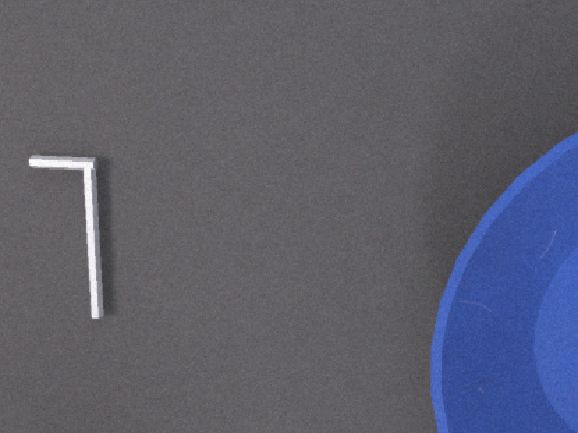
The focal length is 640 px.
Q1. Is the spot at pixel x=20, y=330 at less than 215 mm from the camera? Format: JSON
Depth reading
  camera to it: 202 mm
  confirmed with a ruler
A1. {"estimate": true}

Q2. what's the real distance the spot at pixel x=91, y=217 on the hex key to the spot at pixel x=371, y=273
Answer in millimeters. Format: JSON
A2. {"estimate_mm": 80}

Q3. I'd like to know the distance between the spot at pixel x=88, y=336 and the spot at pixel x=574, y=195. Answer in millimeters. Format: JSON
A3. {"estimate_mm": 144}

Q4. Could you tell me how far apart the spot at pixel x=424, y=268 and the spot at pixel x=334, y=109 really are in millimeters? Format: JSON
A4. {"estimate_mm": 51}

